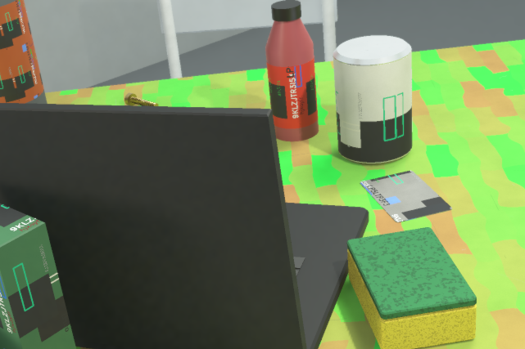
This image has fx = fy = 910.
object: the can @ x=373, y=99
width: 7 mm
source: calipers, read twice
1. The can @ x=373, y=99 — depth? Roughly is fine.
86 cm
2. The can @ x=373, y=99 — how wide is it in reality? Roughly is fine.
Roughly 7 cm. The 7 mm figure must have the wrong number or unit.
